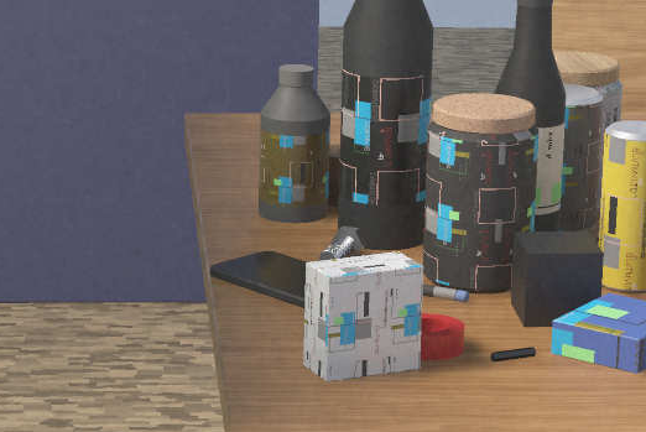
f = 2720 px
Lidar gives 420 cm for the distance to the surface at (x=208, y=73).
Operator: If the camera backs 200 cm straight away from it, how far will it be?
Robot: 620 cm
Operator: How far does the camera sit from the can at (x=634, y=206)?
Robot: 202 cm
